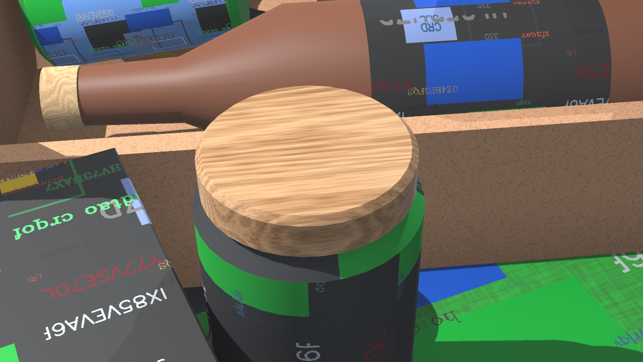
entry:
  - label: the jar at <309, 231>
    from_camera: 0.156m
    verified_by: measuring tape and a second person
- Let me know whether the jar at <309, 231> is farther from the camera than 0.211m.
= no
